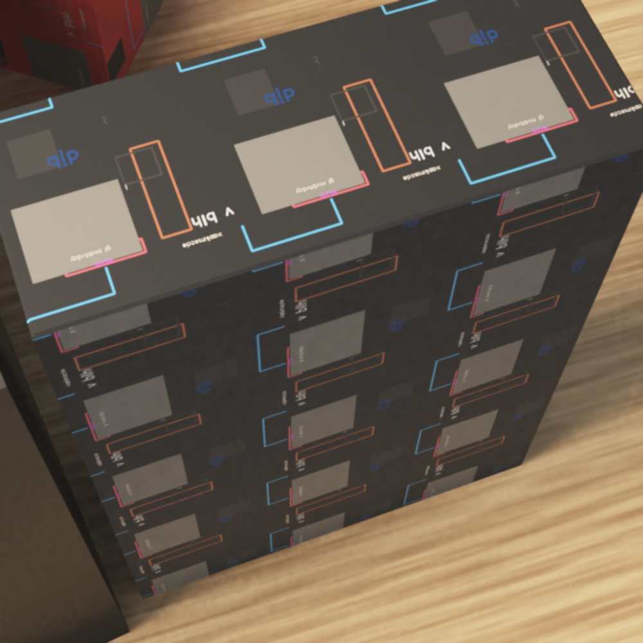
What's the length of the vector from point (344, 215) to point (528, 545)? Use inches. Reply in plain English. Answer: Just about 9.2 inches.
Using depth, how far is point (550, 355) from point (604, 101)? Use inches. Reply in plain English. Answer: roughly 4.5 inches
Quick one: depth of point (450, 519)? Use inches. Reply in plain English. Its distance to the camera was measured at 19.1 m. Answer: 19.1 m can't be right. It looks like about 19.1 inches.
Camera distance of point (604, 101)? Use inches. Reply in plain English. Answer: Maybe 12 inches.
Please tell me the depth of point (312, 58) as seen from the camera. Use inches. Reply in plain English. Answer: Somewhere near 12.2 inches.
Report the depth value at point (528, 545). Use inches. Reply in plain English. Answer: Looks like 18.9 inches.
